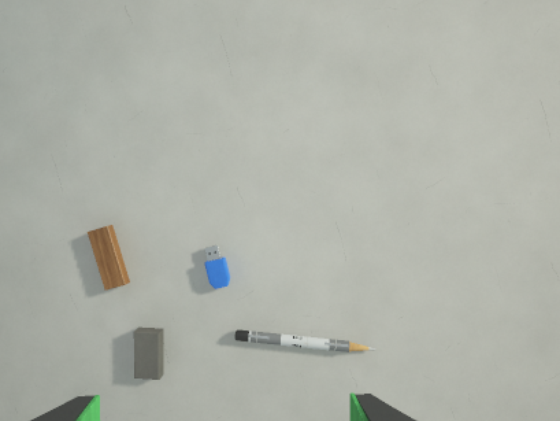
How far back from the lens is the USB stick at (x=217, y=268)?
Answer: 359 mm
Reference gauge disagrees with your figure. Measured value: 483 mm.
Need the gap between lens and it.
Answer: 483 mm
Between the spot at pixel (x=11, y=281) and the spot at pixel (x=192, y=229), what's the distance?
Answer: 246 mm
